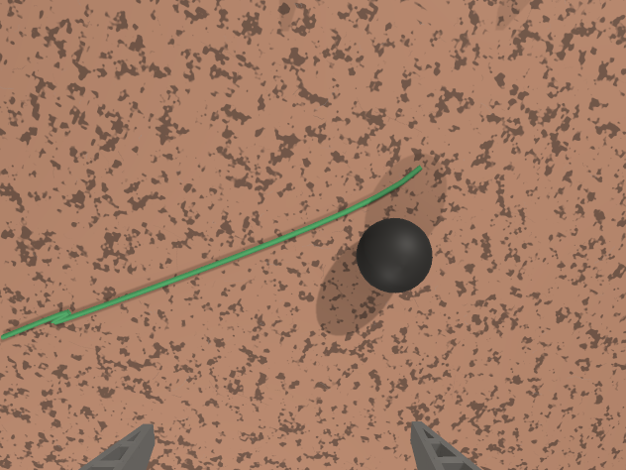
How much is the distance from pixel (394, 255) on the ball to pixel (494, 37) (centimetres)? The distance from pixel (394, 255) on the ball to pixel (494, 37) is 12.7 cm.
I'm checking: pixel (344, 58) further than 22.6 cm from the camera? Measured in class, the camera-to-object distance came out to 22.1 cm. no
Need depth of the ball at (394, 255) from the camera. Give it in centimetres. In camera coordinates, the ball at (394, 255) has a depth of 20.6 cm.
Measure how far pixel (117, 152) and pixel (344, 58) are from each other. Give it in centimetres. Taking depth into account, pixel (117, 152) and pixel (344, 58) are 12.6 cm apart.
